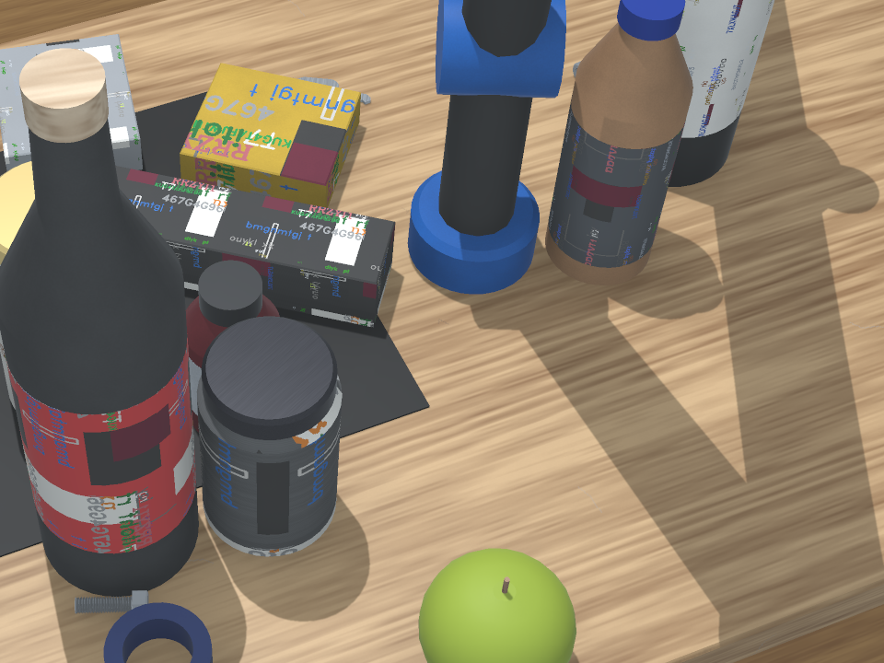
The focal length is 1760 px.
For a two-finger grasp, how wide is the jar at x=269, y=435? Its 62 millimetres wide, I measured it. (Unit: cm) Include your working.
True size ≈ 6.2 cm, as given
There's nothing to calculate: the width is 6.2 cm.
